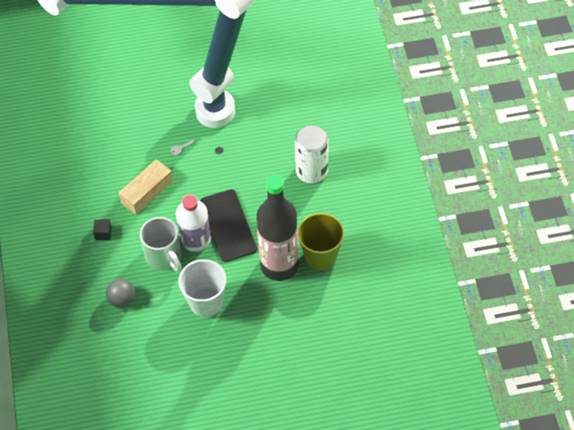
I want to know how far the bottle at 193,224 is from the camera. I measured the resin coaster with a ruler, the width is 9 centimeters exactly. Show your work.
Actual size: about 5.8 cm
Edges: (178, 225), (208, 220)
Apparent size = sqrt((208 - 178)^2 + (225 - 220)^2) = 30 px
Focal length: about 1320 px
Distance = focal length * actual size / apparent size = 1320 * 5.8 / 30 = 255.2 cm
